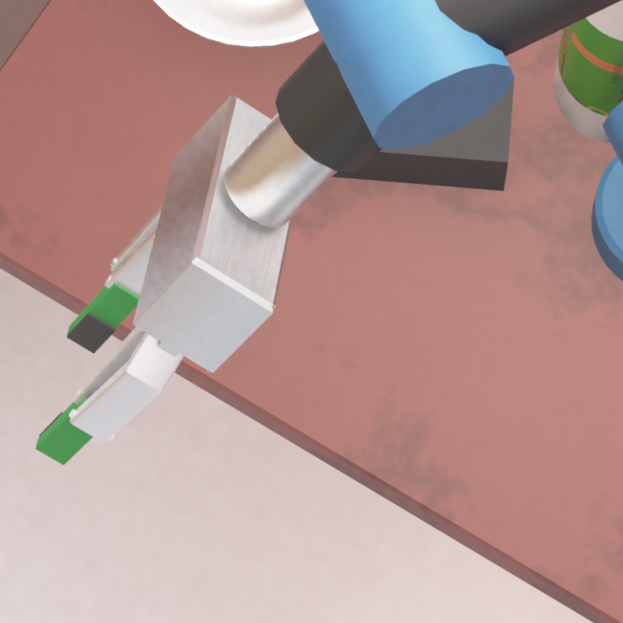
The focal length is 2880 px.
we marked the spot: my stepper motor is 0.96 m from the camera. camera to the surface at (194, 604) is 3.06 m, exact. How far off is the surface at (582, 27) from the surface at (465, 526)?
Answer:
0.37 m
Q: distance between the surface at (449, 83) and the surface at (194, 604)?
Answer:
1.49 m
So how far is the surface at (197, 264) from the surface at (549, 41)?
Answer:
0.6 m
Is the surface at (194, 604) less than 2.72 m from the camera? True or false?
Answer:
False
